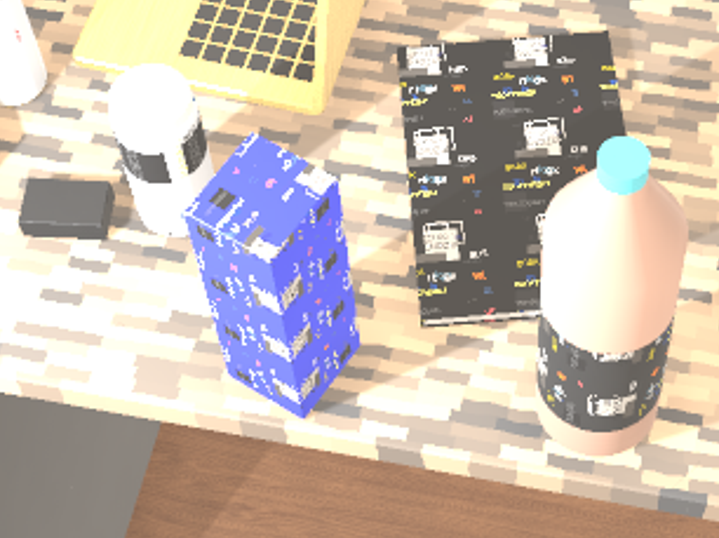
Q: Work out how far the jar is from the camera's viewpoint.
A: 4.1 ft
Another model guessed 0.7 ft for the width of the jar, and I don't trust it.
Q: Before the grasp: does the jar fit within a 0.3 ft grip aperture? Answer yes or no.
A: Yes
